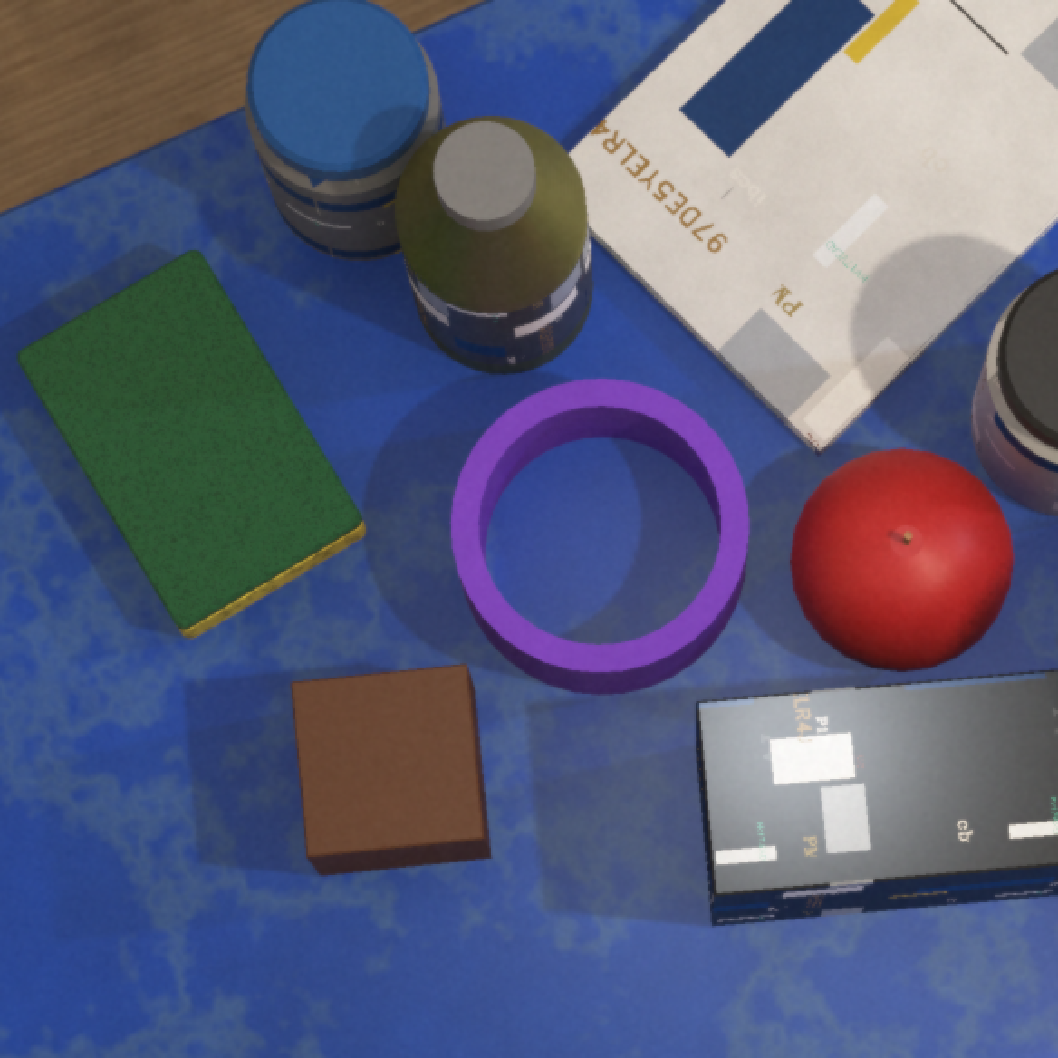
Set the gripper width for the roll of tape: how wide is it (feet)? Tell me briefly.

About 0.3 feet across.

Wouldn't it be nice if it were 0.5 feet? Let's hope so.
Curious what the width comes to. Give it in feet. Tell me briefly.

It's about 0.3 feet across.

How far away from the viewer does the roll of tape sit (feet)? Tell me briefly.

Around 4.7 feet.

